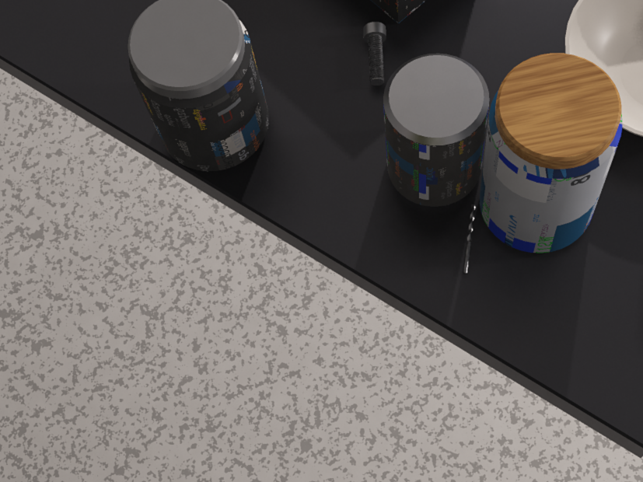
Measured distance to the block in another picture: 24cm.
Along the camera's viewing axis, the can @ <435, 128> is 76cm out.
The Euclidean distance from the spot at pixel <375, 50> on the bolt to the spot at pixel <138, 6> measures 21cm.
